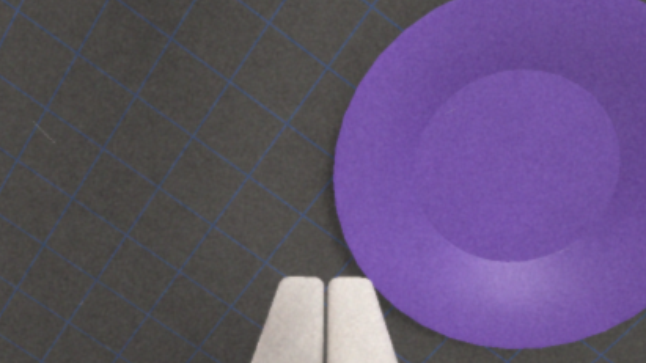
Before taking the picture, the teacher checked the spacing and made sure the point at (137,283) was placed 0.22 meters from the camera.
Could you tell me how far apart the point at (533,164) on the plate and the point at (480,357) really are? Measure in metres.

About 0.085 meters.

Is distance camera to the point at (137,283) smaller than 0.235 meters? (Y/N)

Y.

